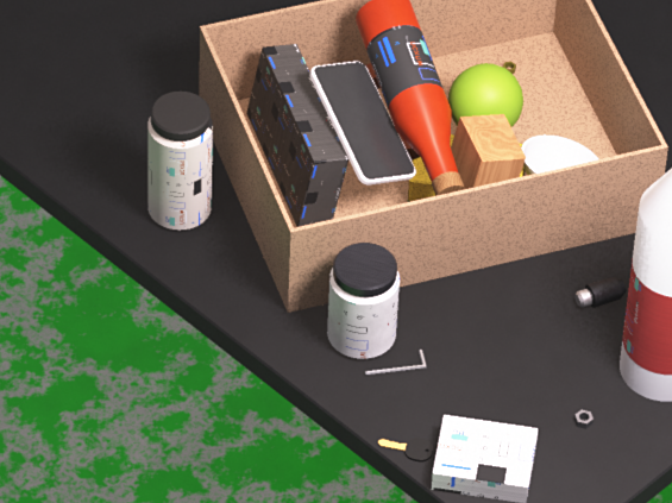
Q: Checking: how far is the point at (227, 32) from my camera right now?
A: Approximately 4.52 m.
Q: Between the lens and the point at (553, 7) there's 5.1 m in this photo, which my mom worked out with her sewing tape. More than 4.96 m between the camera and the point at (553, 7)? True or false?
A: True
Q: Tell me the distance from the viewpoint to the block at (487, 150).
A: It's 4.85 m away.
